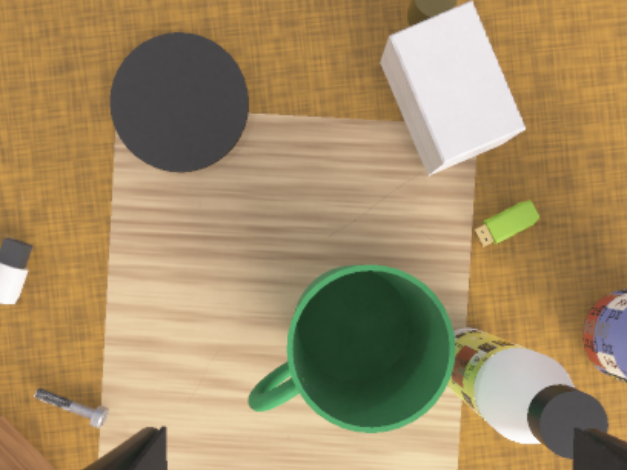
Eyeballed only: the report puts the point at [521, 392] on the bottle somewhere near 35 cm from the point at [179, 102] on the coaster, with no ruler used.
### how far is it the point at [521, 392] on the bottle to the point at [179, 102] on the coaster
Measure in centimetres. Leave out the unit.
29.6

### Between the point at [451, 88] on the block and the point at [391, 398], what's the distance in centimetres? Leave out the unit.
20

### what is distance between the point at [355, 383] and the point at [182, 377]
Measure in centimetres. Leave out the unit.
12.8

